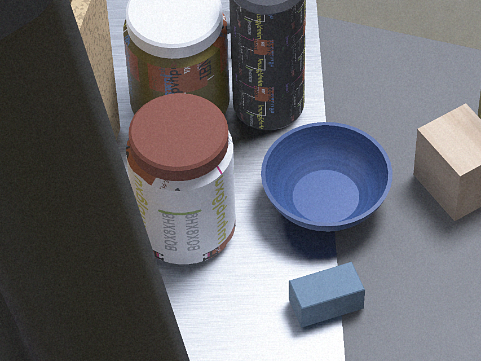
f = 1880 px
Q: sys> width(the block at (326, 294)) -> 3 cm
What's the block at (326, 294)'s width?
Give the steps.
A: Real span ≈ 3.0 cm (as stated)
No estimate is needed, so the answer is 3.0 cm.
